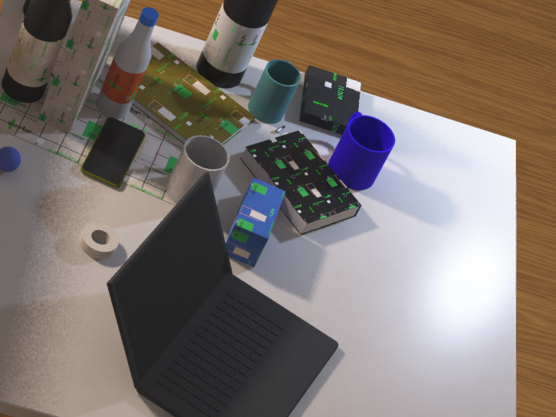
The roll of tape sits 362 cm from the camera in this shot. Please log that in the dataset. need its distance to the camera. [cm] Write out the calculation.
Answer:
Depth = 362.0 cm (from the question)
No estimate is needed, so the answer is 362.0 cm.
